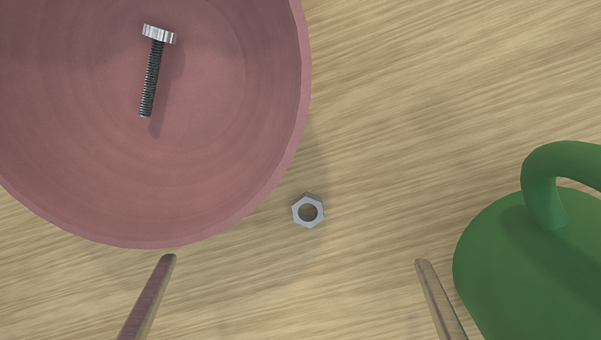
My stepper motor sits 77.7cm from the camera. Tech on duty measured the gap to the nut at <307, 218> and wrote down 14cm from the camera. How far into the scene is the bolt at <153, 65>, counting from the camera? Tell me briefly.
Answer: Depth: 12cm.
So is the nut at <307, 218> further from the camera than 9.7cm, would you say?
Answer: Yes
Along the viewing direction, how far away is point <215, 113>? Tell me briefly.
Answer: The depth is 13cm.
